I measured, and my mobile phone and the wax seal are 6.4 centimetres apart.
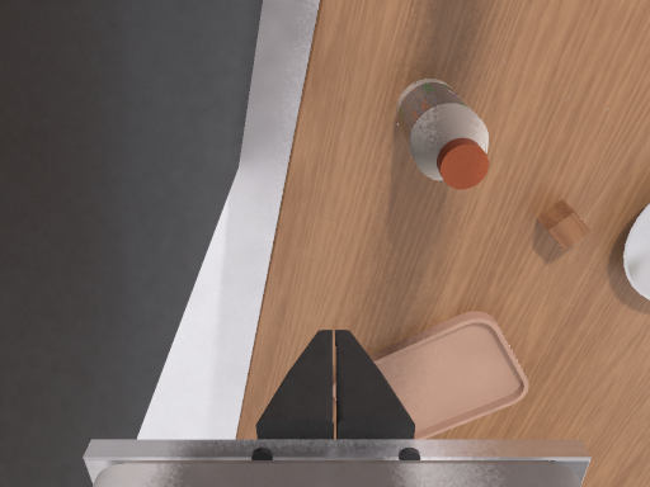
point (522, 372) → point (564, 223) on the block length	19.2 centimetres
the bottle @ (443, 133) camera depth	33.9 centimetres
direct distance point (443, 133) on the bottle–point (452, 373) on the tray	33.5 centimetres
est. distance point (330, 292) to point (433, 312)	11.1 centimetres
